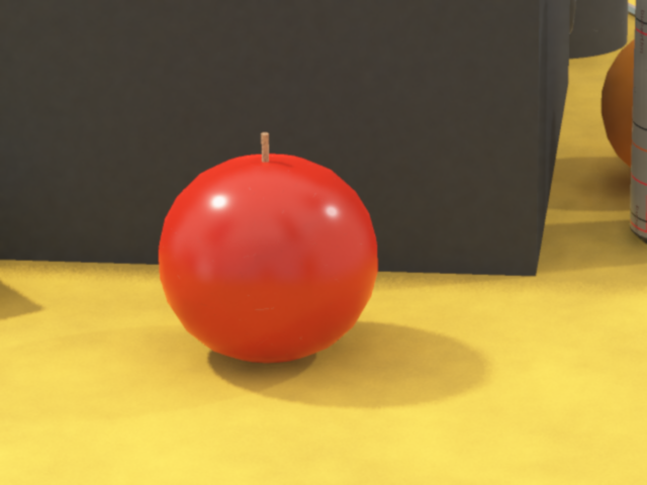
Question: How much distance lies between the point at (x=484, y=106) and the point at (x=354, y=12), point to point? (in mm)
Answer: 62 mm

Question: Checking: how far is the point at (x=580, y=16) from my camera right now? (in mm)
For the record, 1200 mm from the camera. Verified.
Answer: 1200 mm

